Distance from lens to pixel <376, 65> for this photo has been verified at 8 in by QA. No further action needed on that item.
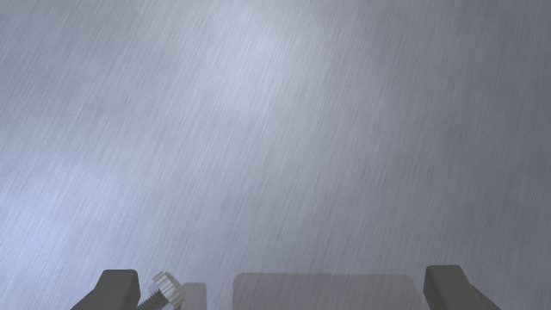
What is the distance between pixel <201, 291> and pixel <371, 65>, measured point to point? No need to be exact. 4 in
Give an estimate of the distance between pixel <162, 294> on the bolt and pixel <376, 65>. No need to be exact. 5 in
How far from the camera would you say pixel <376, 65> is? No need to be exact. 8 in
